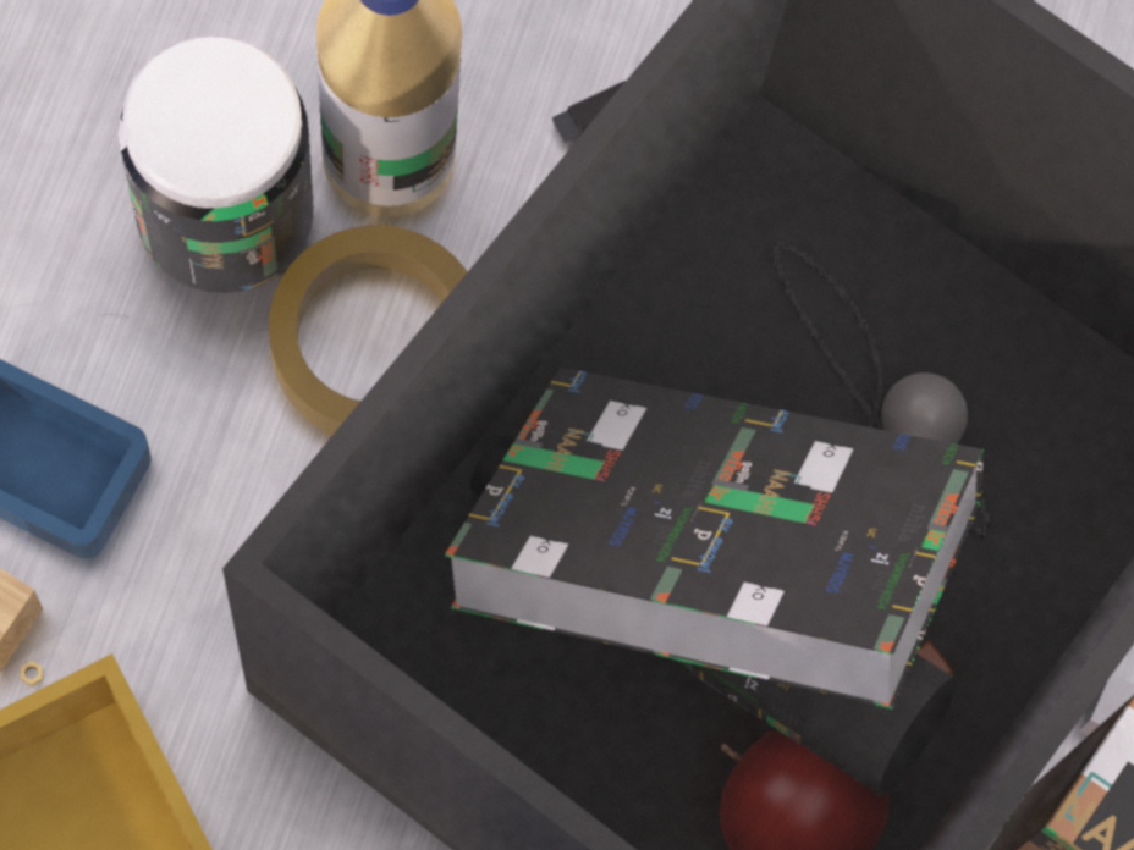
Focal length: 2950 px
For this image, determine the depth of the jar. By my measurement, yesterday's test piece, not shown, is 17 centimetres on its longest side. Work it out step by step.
True span ≈ 8.3 cm
Endpoints: (126, 174), (310, 153)
Span in pixels = √((310 - 126)² + (174 - 153)²) = 185 px
Depth = focal length · true span / span in pixels = 2950 · 8.3 / 185 = 132.4 cm
